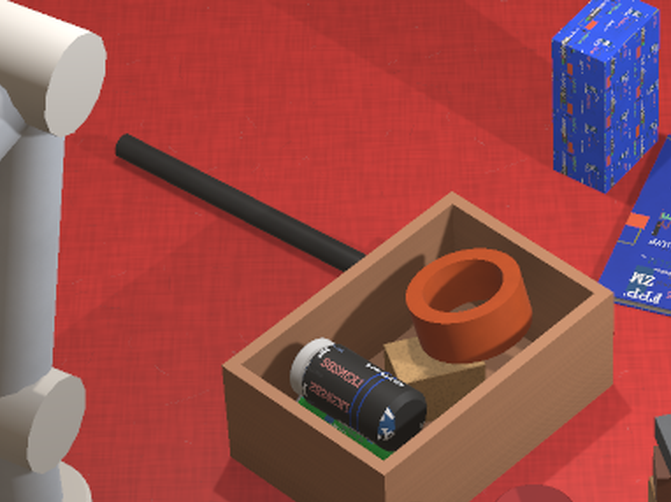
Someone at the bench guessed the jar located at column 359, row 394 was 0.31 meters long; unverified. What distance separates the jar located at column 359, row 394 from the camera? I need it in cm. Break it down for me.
Physical size ≈ 13.1 cm
Edge pixels: (298, 357), (419, 431)
Apparent size = √((419 - 298)² + (431 - 357)²) = 142 px
Focal length ≈ 4180 px
Depth = focal length · physical size / apparent size = 4180 · 13.1 / 142 = 385.6 cm
